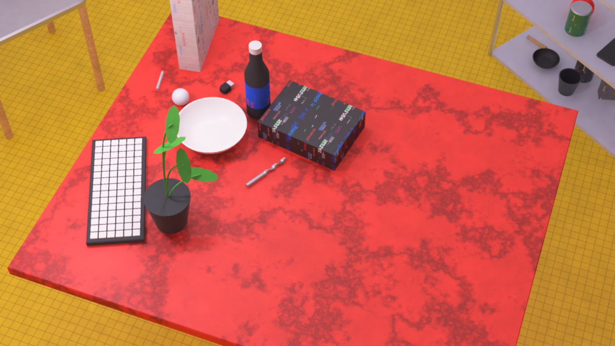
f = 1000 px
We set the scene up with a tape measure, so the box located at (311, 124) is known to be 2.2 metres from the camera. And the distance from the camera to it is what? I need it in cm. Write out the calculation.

Distance from the camera = 220.0 cm (from the question)
So the depth is 220.0 cm.
